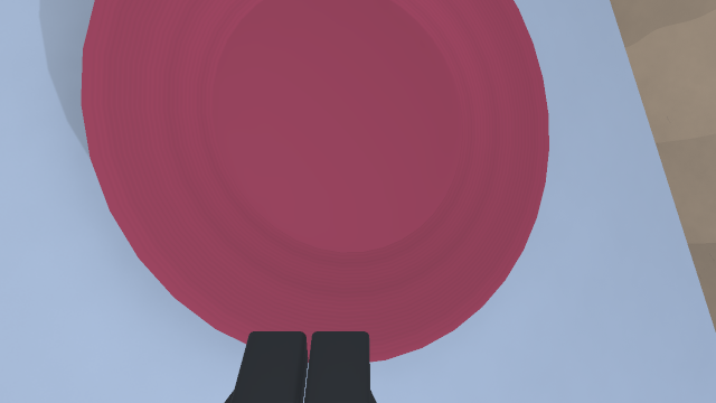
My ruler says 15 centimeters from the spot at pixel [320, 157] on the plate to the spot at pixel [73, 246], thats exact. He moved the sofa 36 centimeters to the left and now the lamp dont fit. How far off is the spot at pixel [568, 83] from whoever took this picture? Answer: 43.6 centimeters.
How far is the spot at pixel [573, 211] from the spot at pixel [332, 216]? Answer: 22.6 centimeters.
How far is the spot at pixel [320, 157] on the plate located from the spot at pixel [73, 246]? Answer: 15 centimeters.
